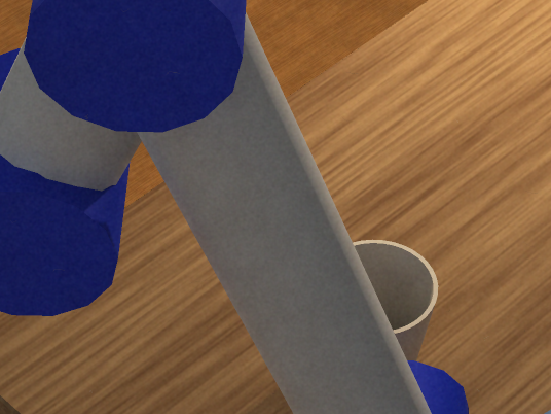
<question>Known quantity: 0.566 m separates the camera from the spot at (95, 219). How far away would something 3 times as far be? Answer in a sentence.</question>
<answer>That comes to 1.698 m.</answer>
